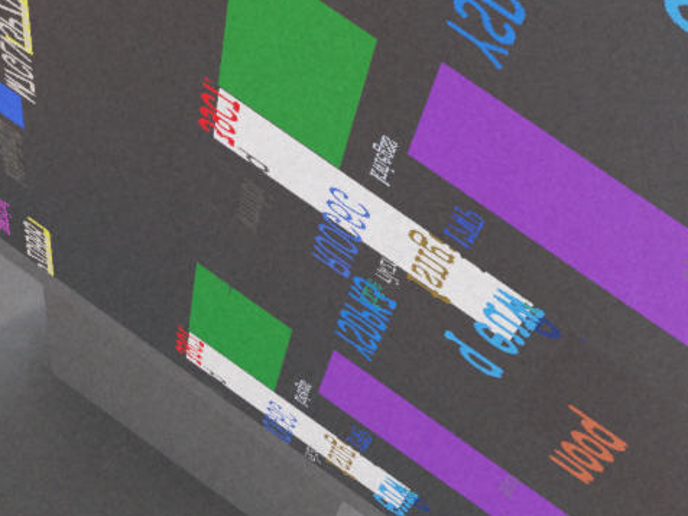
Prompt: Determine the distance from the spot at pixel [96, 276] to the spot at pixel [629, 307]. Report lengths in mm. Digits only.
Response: 114

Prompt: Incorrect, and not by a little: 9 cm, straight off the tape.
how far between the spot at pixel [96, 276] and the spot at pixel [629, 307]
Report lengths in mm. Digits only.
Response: 90

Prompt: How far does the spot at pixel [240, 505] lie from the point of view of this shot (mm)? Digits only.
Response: 324

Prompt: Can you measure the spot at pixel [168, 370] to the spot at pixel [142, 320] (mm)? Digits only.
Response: 15

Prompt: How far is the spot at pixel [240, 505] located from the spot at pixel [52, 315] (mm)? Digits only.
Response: 44

